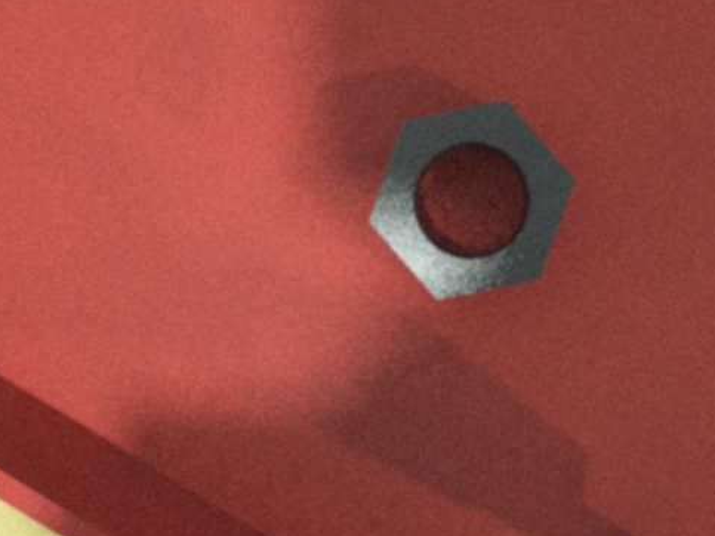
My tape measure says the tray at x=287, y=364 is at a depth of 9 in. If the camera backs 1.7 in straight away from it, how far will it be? 10.7 in.
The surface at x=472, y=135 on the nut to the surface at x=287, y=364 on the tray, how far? Roughly 3.3 in.
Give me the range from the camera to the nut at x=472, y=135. Roughly 7.6 in.
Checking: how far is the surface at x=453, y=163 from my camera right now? Roughly 8.6 in.
